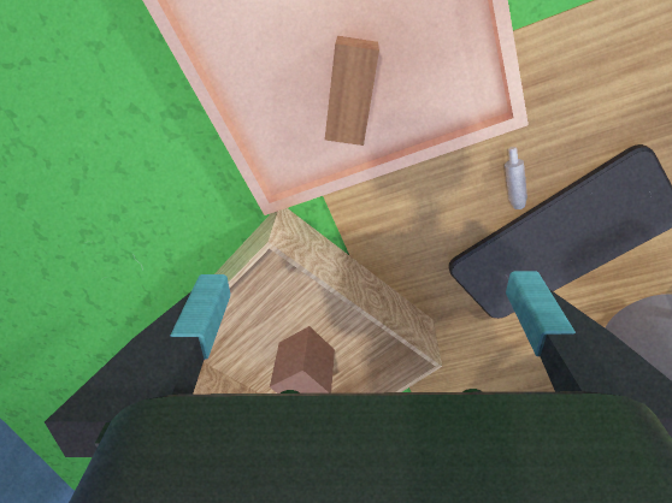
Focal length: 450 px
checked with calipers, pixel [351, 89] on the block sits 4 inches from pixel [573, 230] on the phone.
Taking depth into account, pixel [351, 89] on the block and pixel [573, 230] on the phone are 4 inches apart.
